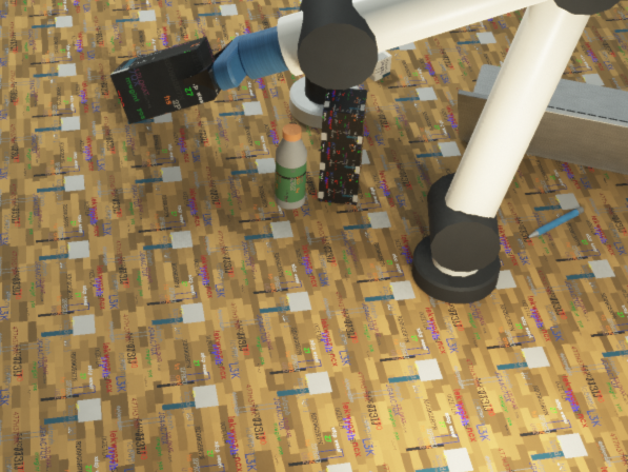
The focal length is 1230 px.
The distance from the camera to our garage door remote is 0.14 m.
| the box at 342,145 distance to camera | 1.95 m |
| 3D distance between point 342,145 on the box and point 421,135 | 0.27 m |
